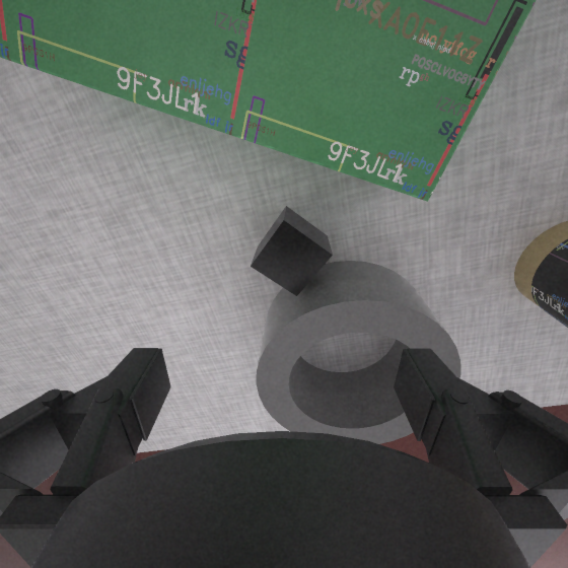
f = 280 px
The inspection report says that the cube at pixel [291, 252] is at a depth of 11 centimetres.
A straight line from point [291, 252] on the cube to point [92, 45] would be 8 centimetres long.
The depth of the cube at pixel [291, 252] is 11 centimetres.
